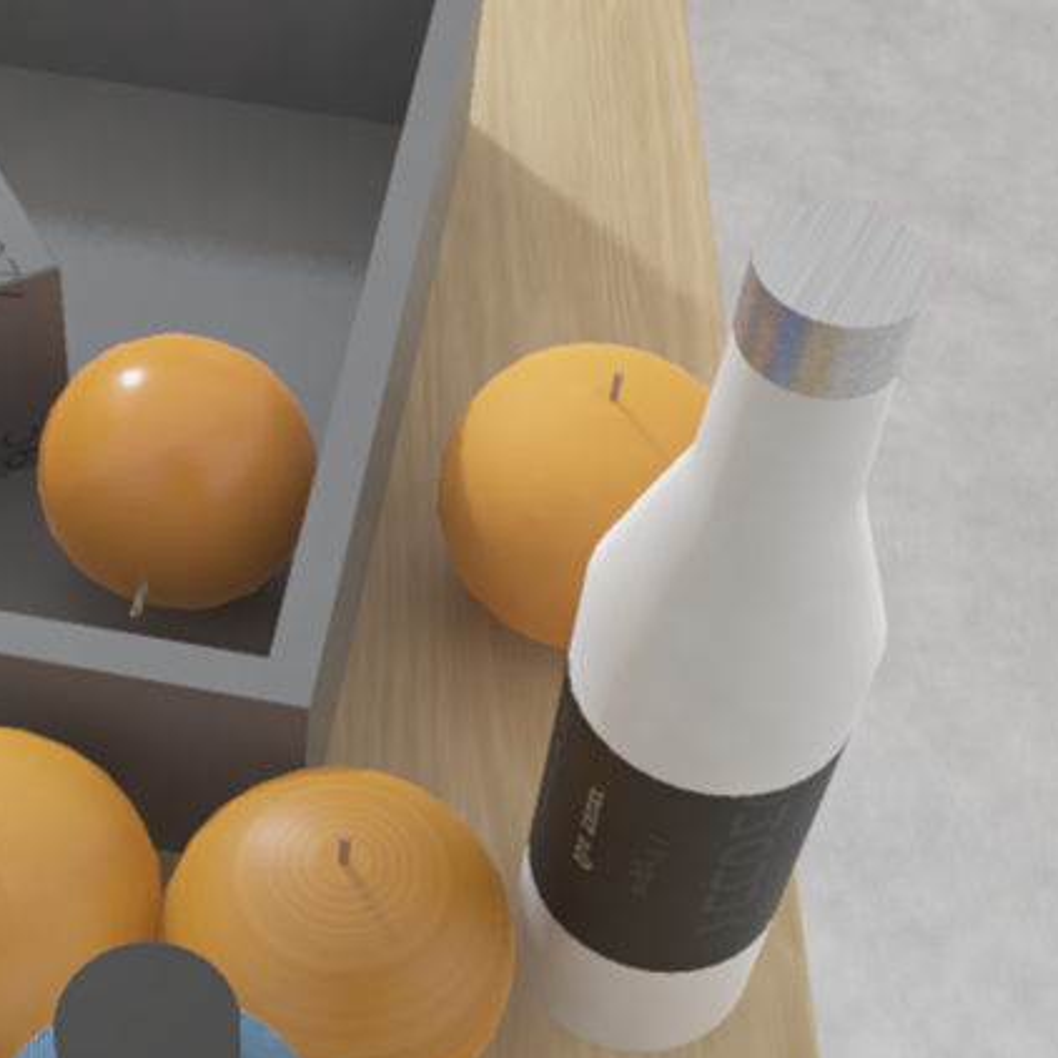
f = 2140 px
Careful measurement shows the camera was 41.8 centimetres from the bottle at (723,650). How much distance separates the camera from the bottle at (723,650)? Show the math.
Depth ≈ 41.8 cm (from the question)
Answer: 41.8 cm
